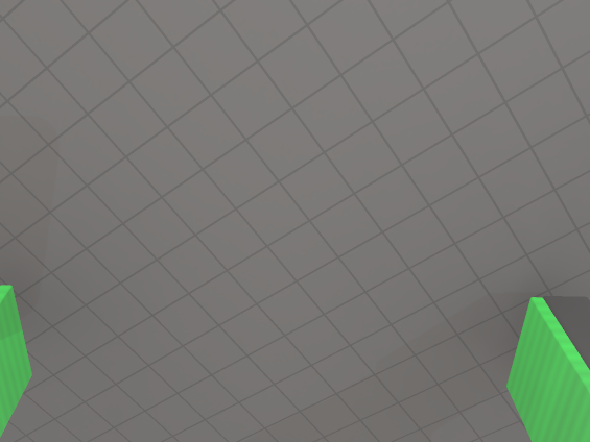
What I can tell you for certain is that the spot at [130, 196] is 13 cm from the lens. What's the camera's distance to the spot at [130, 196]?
13 cm.
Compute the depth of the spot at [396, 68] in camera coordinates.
It's 11.7 cm away.
